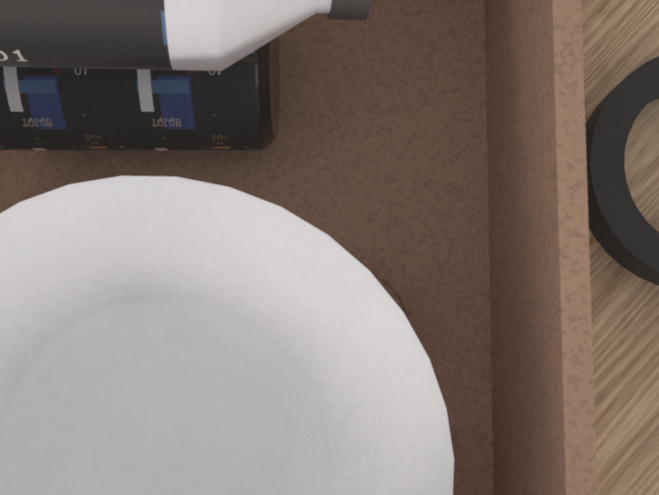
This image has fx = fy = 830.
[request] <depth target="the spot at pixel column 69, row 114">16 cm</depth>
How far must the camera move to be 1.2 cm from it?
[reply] 14.8 cm
